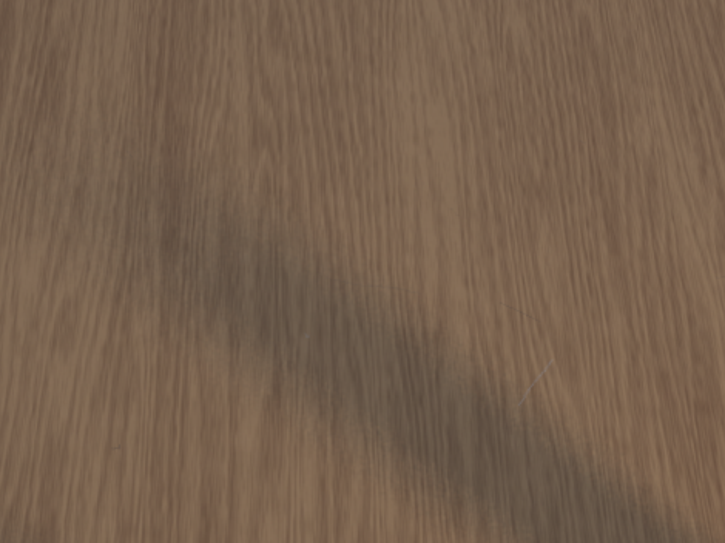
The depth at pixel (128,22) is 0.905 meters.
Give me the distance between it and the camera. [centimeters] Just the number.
90.5
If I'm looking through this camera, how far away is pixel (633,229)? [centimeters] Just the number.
88.2
